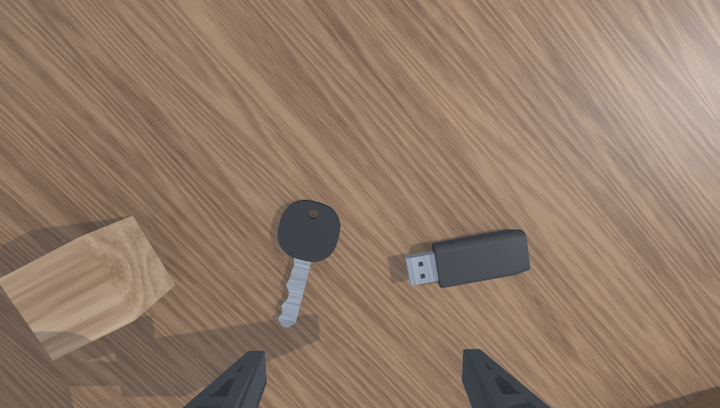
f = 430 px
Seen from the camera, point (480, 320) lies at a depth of 7.4 inches.
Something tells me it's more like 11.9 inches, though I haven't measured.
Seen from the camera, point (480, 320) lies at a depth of 7.4 inches.
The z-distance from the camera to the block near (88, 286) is 5.8 inches.
